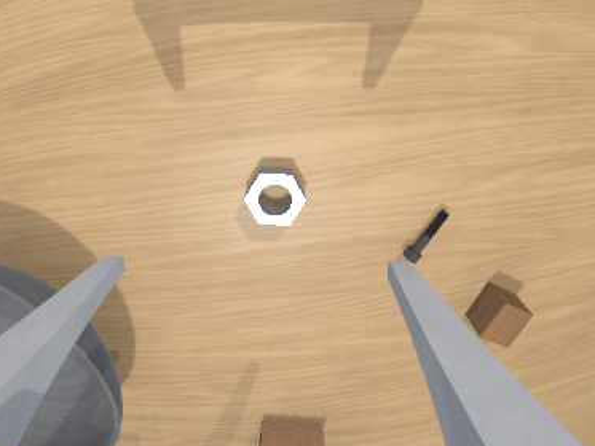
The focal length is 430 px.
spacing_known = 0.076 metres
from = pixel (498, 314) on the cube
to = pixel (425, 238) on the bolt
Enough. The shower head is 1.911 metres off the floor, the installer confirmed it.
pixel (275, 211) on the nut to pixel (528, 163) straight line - 0.169 metres
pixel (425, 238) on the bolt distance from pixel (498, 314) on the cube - 0.076 metres
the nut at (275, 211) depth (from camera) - 0.252 metres
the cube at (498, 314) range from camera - 0.264 metres
